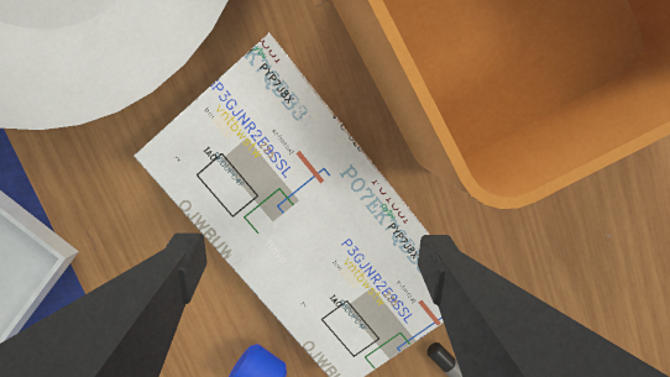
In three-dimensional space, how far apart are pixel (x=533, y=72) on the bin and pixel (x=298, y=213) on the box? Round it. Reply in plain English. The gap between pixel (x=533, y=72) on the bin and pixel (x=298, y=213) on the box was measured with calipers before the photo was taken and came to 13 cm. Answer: 13 cm, as you mentioned.
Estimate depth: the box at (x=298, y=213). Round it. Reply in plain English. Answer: It's 19 cm away.
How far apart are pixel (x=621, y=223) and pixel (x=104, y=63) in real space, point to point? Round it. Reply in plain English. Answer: I get 27 cm.
